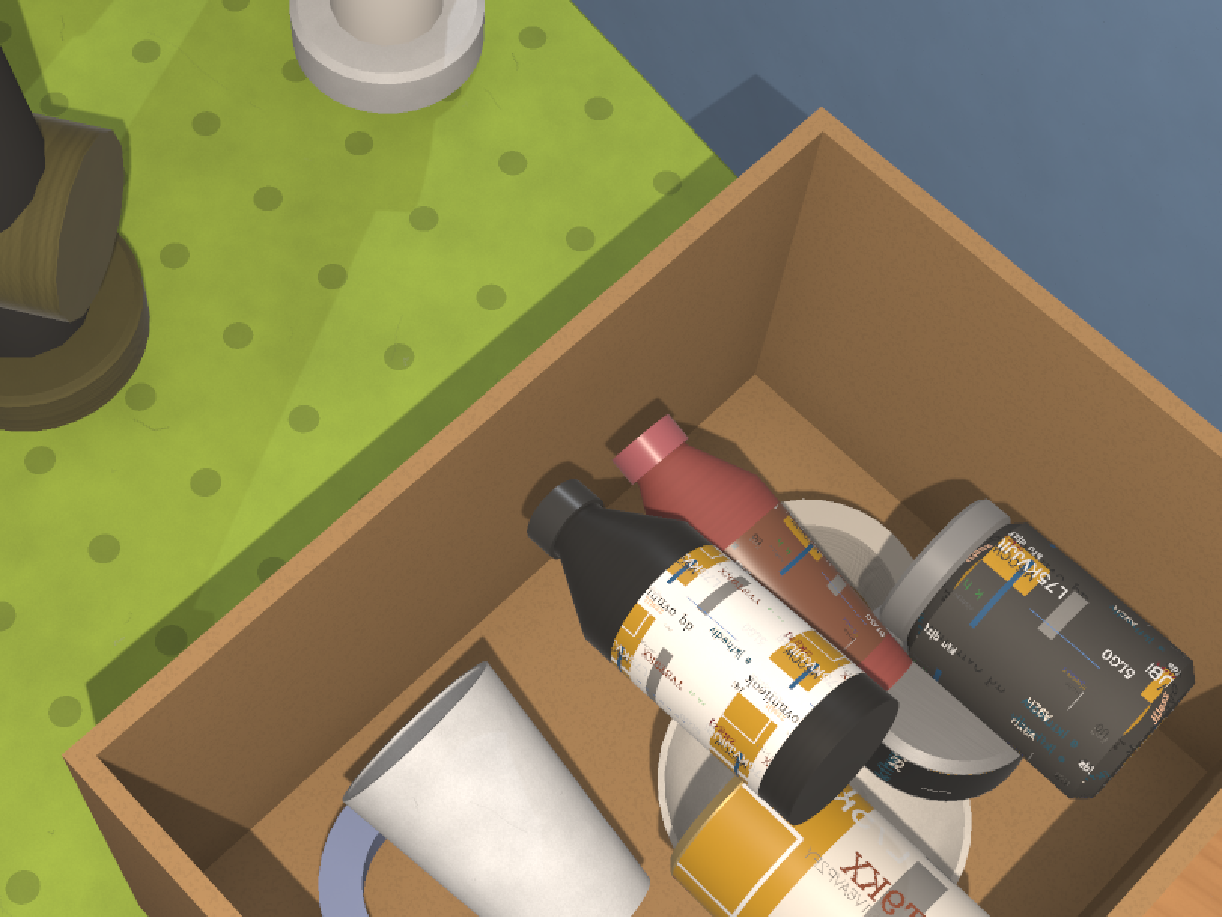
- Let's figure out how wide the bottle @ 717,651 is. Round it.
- About 6 centimetres.
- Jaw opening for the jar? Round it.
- About 7 centimetres.
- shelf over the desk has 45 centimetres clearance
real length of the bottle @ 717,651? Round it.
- About 16 centimetres.
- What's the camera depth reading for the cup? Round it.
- About 86 centimetres.
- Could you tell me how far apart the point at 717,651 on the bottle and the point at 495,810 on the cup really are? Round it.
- About 13 centimetres.
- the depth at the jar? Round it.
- About 83 centimetres.
